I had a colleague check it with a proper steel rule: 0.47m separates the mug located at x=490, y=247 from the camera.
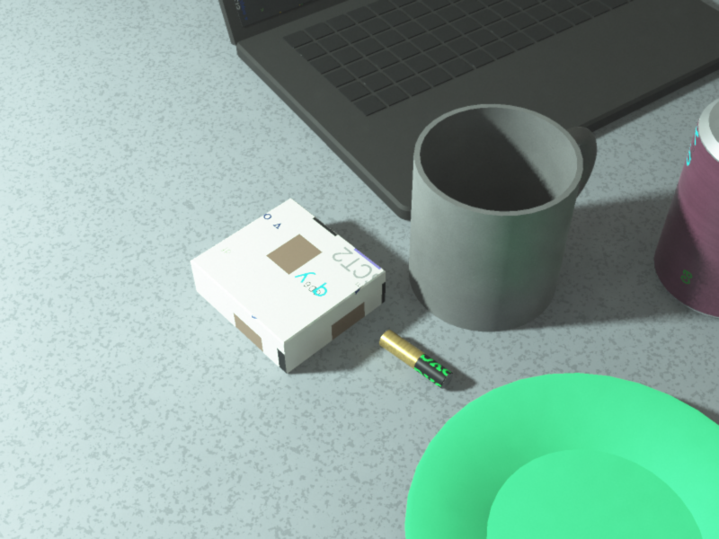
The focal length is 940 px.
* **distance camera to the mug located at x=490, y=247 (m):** 0.47
